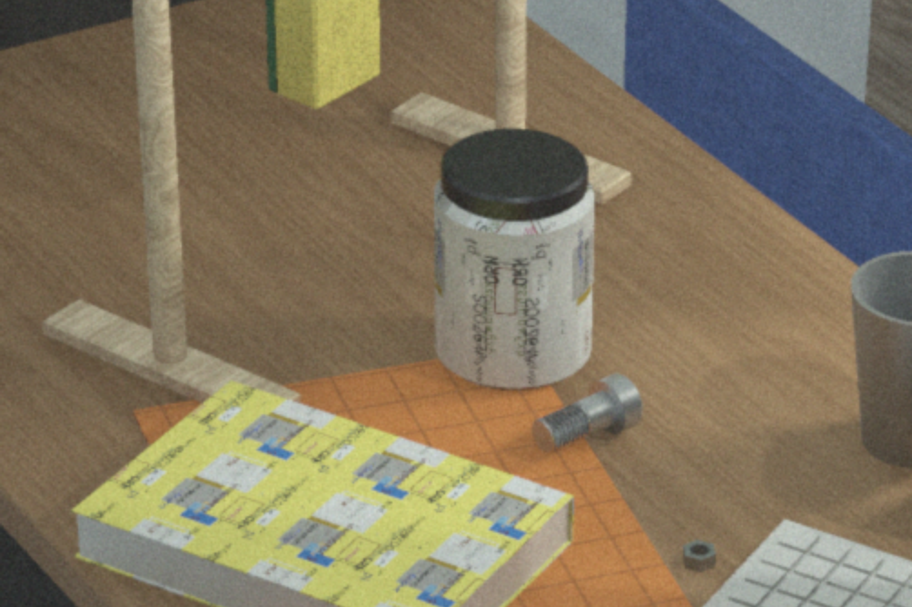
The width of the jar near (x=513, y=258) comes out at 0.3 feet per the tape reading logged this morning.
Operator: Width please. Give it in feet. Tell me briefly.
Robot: 0.3 feet wide.
